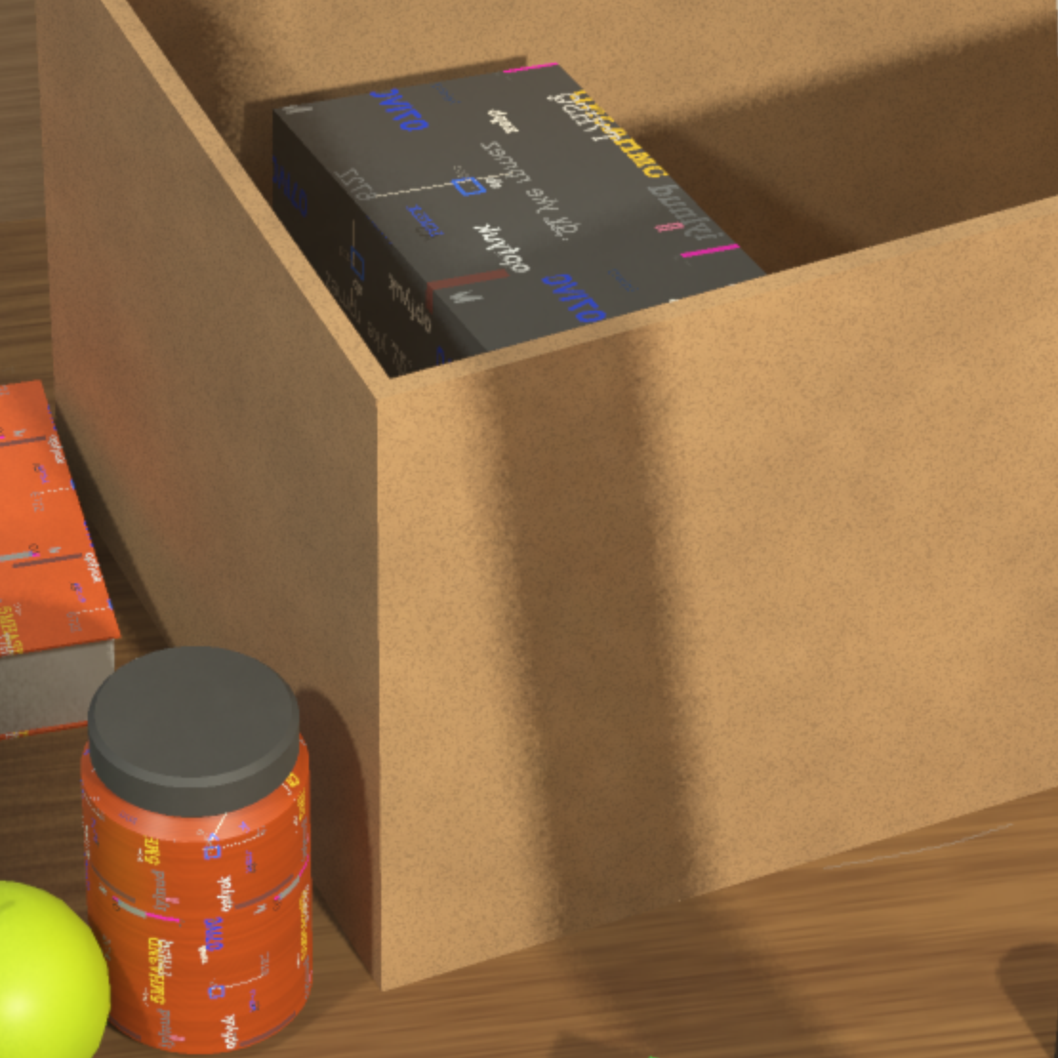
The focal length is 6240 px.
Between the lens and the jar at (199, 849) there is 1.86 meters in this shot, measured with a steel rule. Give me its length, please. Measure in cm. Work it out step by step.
Distance from the camera = 186.0 cm (your figure)
Opposite edges: (189, 646), (206, 1052)
Size in pixels = √((206 - 189)² + (1052 - 646)²) = 406 px
Real size = distance from the camera × size in pixels / focal length = 186.0 × 406 / 6240 = 12.1 cm
